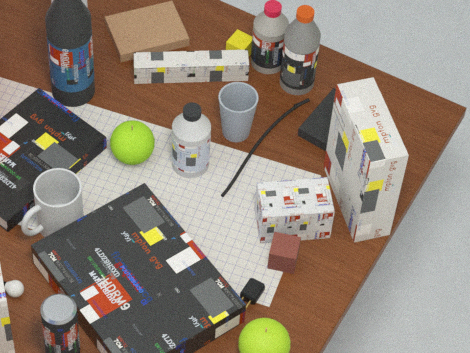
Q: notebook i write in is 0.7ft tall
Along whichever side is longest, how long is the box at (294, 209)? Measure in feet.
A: 0.4ft
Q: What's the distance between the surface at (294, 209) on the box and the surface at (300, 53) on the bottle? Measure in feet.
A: 1ft
